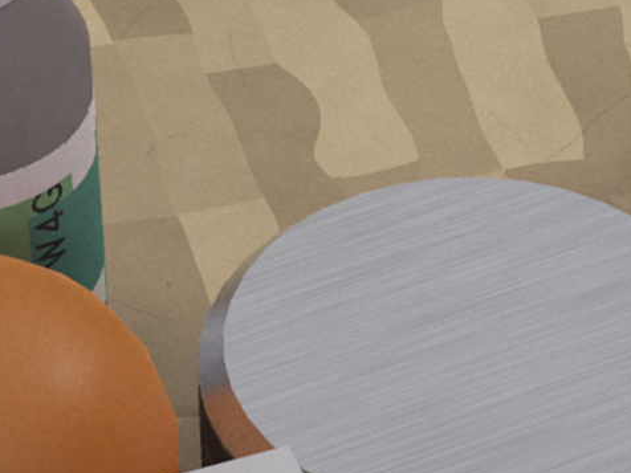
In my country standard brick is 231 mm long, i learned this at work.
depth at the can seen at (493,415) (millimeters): 506
